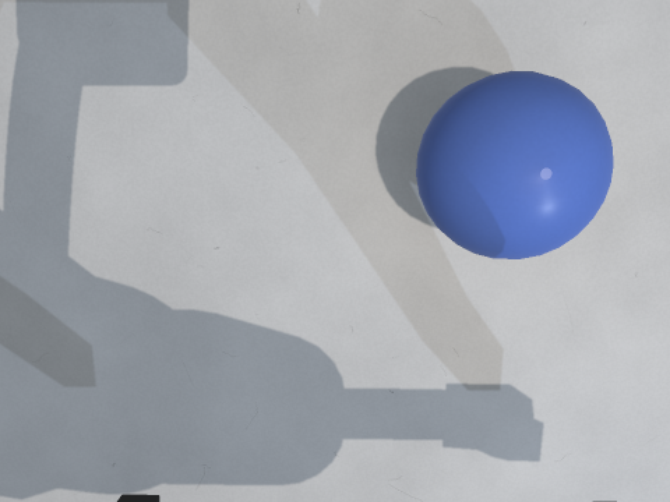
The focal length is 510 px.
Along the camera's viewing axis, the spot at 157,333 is 15 centimetres out.
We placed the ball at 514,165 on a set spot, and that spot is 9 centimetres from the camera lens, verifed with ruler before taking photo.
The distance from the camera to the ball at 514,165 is 9 centimetres.
